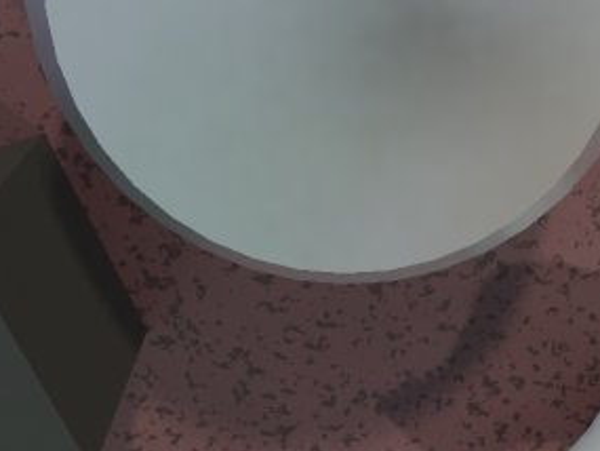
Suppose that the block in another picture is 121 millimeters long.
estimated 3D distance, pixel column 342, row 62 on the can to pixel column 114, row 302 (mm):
74
